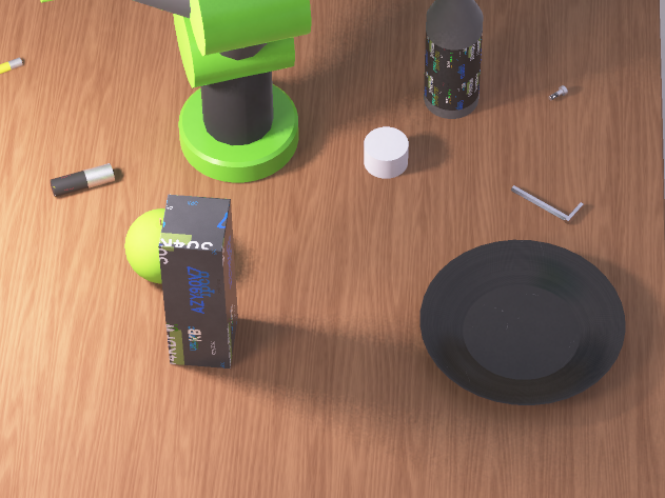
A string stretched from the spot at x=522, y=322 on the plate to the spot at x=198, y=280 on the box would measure 1.2 ft.
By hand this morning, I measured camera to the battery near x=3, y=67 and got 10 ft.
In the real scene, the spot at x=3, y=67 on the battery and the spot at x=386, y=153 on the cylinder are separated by 1.5 ft, point to point.
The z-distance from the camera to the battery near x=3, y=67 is 10 ft.
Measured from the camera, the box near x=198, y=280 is 8.8 ft away.
